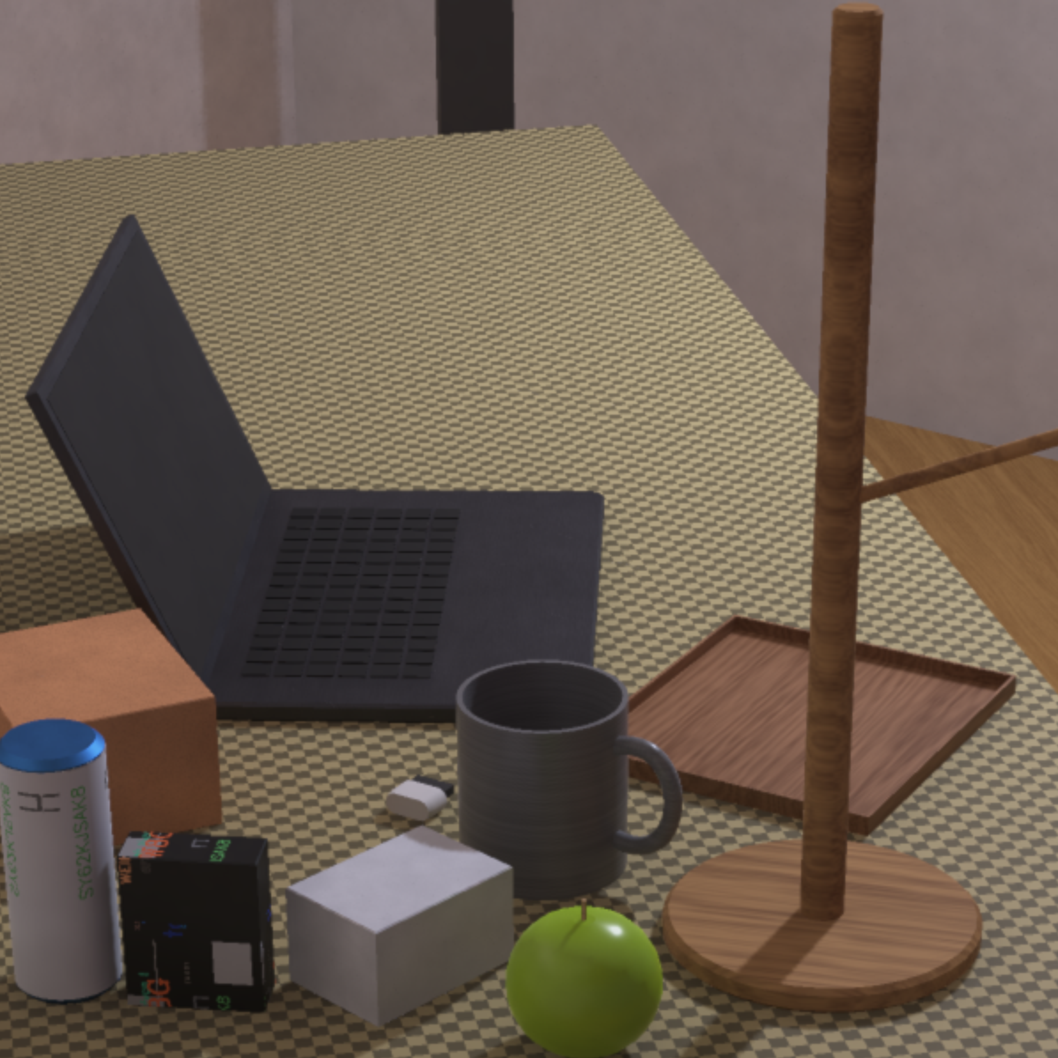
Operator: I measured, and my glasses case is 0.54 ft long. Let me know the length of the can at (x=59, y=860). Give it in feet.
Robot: close to 0.5 ft
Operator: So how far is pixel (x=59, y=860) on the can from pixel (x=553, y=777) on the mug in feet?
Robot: About 0.9 ft, straight-line.
